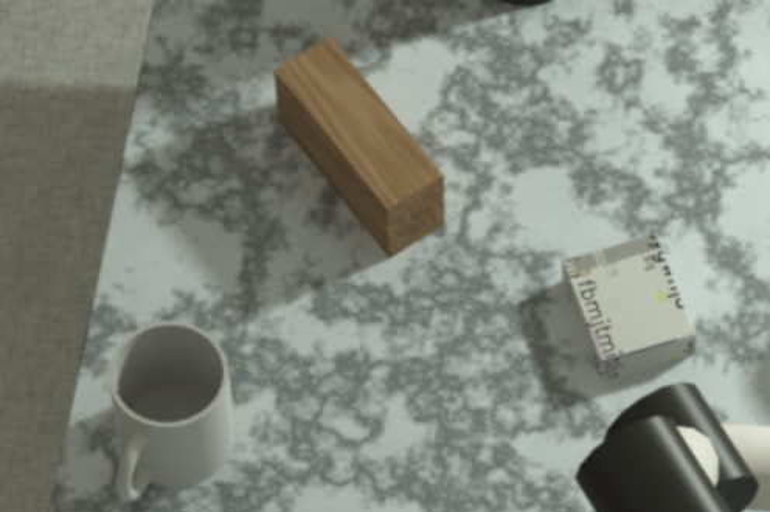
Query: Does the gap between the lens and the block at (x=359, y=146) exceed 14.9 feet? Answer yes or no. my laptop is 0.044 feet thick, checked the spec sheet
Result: no
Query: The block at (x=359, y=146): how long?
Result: Probably 0.5 feet.
